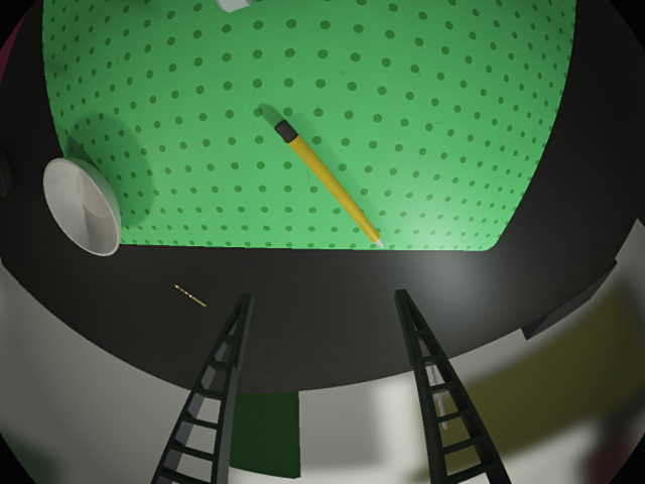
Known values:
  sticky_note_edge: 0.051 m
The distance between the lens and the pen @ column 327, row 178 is 0.163 m.
